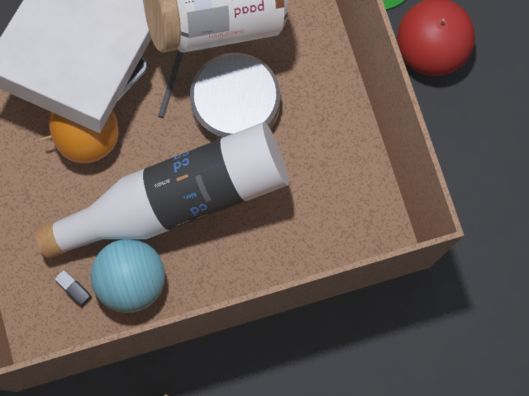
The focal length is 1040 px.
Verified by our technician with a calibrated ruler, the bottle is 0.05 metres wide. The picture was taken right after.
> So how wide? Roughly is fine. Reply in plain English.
For the bottle, the width is 0.05 metres.
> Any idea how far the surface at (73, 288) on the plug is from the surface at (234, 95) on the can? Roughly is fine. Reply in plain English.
Going straight from the surface at (73, 288) on the plug to the surface at (234, 95) on the can covers 0.2 metres.
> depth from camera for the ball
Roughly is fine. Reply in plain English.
Measured from the camera, the ball is 0.79 metres away.
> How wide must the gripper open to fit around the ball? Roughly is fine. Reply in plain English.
Measured across, the ball comes to 0.06 metres.
